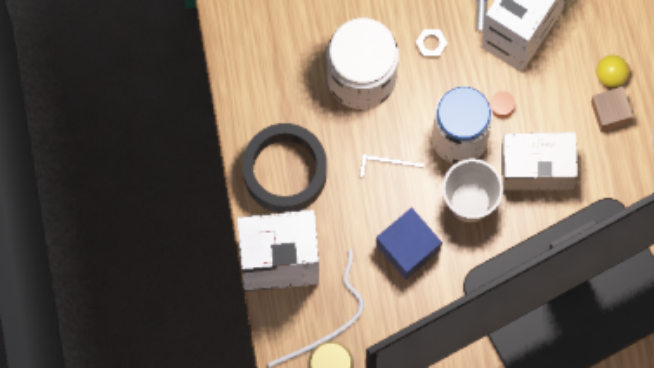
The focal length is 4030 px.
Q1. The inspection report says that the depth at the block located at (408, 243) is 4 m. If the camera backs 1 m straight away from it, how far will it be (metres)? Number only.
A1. 5

